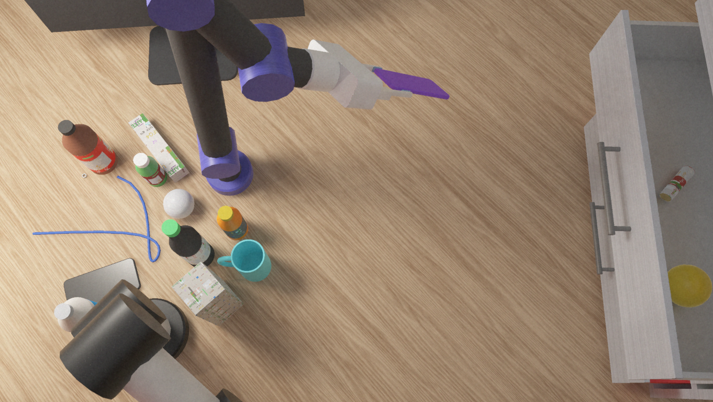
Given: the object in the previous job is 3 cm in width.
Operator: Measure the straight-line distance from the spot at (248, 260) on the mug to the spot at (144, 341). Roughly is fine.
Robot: 42 cm
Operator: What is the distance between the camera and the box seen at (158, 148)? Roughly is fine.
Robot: 128 cm
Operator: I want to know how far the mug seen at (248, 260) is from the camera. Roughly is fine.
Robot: 124 cm
